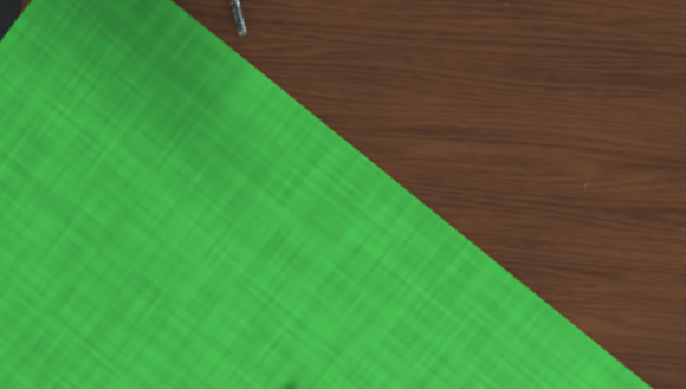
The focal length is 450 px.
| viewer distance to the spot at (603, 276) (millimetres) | 261 |
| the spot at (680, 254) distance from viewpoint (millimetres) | 264 |
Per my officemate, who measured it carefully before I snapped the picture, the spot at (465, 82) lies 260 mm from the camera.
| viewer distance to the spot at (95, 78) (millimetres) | 247 |
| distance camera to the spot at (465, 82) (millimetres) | 260 |
